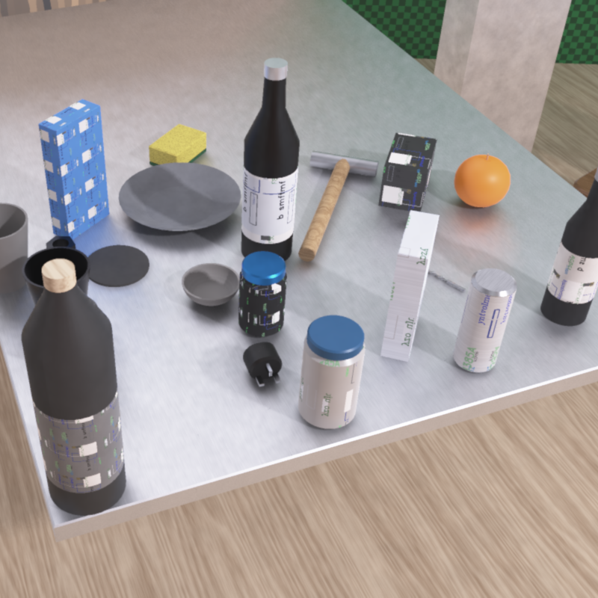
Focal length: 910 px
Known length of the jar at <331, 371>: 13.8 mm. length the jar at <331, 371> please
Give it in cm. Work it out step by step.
13.8 mm can't be right, so I'll go by the picture.
Depth ~ 105.5 cm
Edges: (324, 428), (338, 315)
Size in pixels = sqrt((338 - 324)**2 + (428 - 315)**2) = 114 px
Physical size = depth * size in pixels / focal length = 105.5 * 114 / 910 = 13.2 cm
